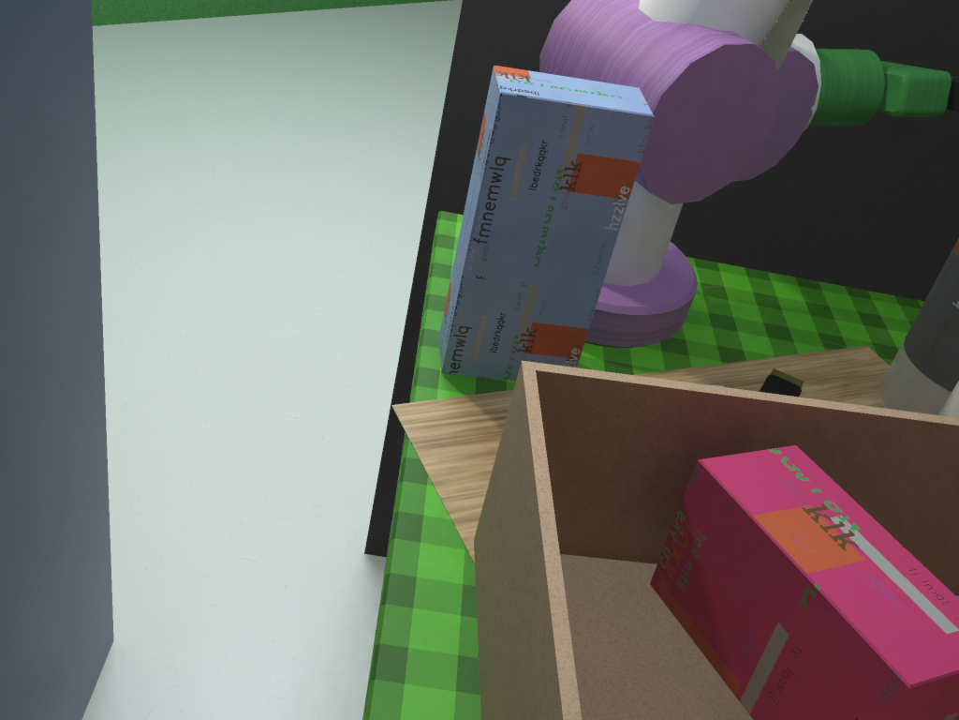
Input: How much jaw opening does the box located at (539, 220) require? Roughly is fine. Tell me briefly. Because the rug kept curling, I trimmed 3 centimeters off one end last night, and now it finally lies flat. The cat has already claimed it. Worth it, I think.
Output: Close to 9 centimeters.
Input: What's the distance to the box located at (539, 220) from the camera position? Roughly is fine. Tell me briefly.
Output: The box located at (539, 220) sits about 59 centimeters away.
